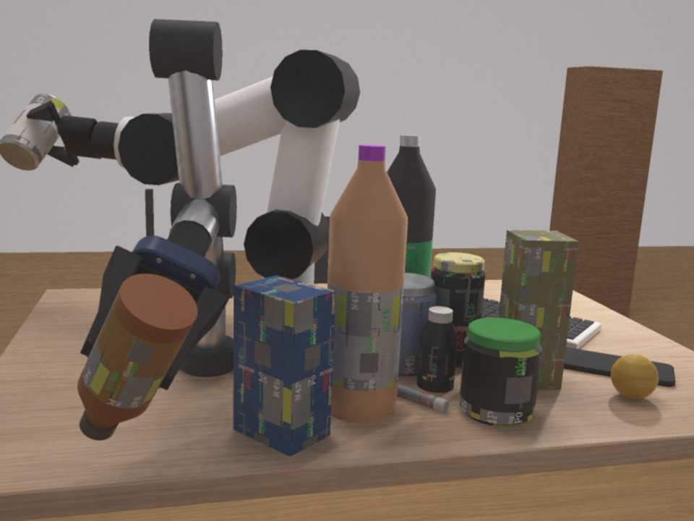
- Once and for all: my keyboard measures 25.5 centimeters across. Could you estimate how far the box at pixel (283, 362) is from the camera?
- 69 centimeters.
